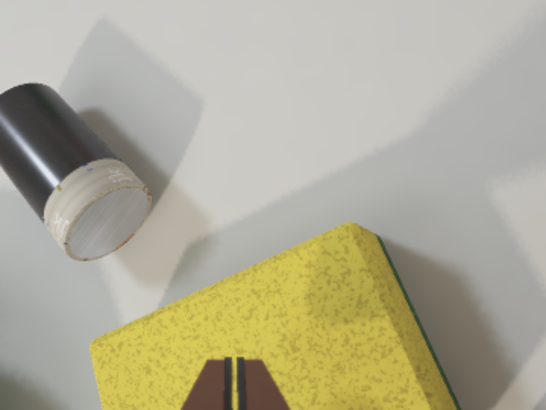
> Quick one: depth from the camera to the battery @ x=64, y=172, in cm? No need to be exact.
Depth: 17 cm.
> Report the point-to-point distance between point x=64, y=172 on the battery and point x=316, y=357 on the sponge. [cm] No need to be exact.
Straight line: 9 cm.
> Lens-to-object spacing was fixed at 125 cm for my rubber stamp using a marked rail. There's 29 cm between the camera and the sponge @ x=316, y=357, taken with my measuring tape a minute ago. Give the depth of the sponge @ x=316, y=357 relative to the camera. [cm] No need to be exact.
The camera is 29 cm from the sponge @ x=316, y=357.
